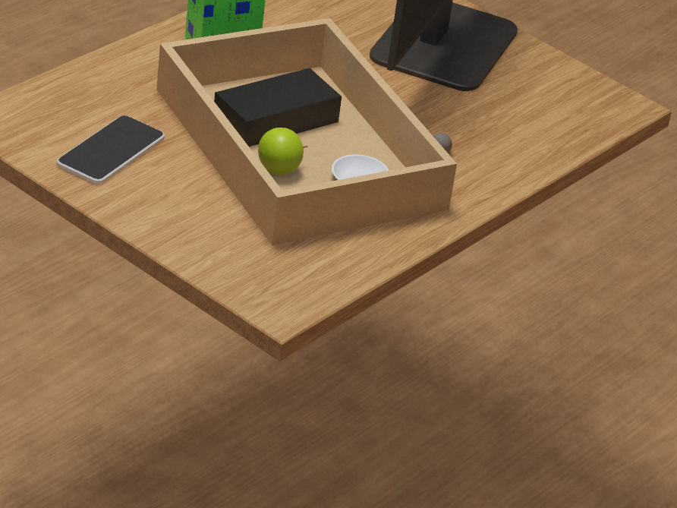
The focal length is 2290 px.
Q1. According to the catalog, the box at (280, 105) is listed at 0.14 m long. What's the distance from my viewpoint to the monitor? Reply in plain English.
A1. The camera is separated from the monitor by 2.93 m.

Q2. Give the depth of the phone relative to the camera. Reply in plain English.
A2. Measured from the camera, the phone is 2.63 m away.

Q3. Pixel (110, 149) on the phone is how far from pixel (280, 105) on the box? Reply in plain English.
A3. The 3D distance between pixel (280, 105) on the box and pixel (110, 149) on the phone comes to 0.21 m.

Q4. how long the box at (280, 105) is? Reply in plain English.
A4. The span of the box at (280, 105) along its longest direction is 0.14 m.

